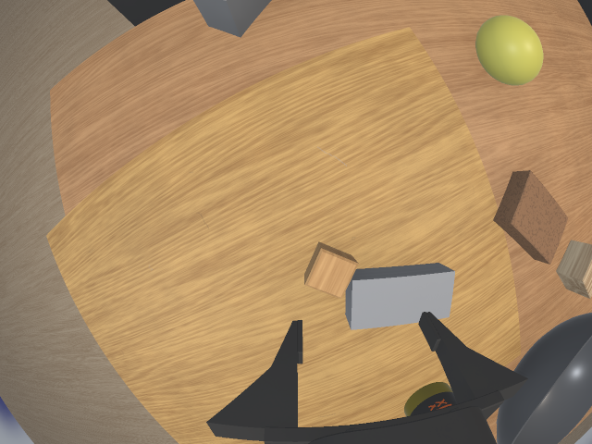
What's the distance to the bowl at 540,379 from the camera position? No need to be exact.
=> 12 cm
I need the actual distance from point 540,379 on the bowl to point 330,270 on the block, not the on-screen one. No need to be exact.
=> 20 cm
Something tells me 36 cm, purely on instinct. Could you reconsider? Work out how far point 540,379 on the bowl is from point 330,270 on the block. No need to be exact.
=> 20 cm
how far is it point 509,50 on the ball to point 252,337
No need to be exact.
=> 27 cm
